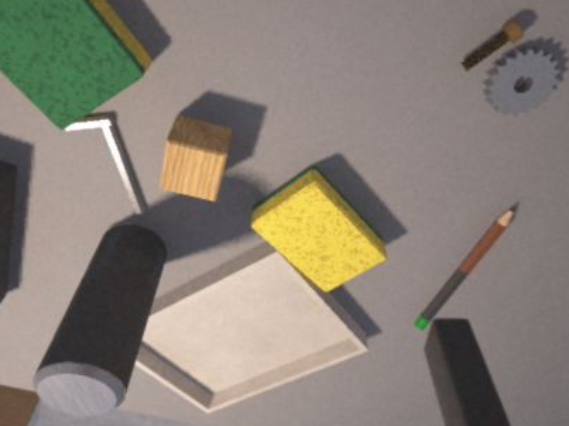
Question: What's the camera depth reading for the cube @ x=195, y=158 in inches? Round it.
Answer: Roughly 11 in

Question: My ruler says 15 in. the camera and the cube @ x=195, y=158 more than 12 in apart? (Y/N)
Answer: Y

